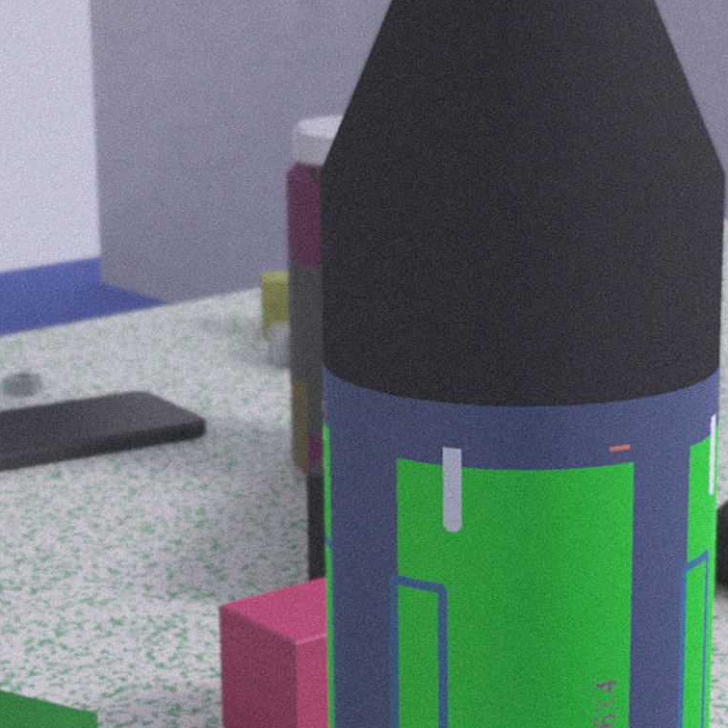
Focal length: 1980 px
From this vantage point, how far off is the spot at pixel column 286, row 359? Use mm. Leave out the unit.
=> 1018
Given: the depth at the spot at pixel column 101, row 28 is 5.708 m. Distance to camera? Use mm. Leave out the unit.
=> 5708
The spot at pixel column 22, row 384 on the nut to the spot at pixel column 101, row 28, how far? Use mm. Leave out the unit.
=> 4876
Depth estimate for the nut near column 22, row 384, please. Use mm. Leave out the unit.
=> 967
